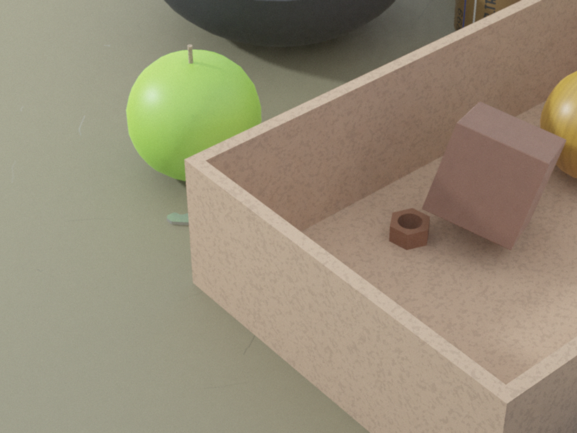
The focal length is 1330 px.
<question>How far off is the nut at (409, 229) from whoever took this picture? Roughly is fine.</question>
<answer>26 inches</answer>
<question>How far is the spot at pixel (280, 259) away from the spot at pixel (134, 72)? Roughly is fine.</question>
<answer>11 inches</answer>
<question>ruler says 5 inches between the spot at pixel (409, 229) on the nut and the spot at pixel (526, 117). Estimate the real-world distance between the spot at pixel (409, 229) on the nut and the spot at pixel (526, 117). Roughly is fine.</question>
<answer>5 inches</answer>
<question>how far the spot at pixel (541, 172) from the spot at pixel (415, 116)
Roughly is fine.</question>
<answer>3 inches</answer>
